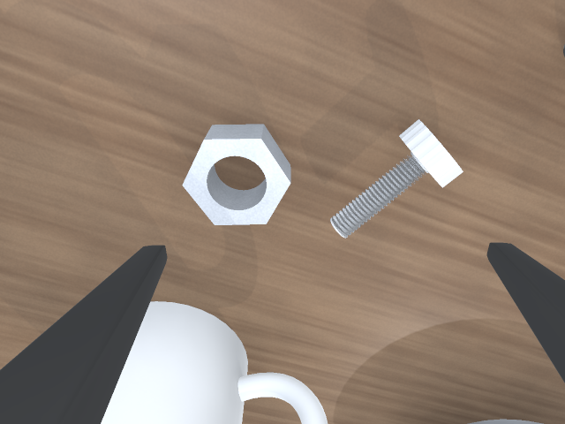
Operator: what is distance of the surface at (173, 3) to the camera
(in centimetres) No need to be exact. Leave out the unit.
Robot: 14
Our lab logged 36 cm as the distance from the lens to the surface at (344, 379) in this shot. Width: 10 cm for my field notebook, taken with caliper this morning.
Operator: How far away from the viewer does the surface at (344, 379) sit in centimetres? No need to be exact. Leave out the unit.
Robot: 36
